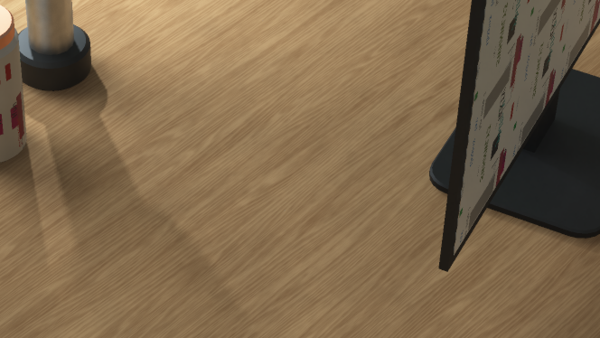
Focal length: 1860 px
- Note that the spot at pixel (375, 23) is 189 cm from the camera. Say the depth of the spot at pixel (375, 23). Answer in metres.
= 1.89
